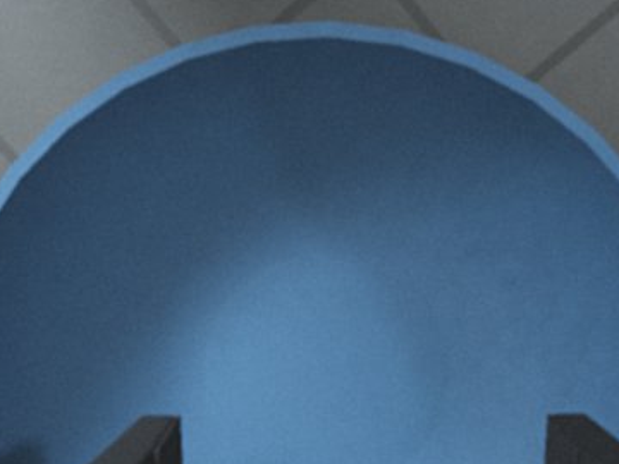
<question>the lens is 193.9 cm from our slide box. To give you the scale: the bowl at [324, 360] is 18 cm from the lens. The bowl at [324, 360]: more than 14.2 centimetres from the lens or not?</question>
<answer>yep</answer>
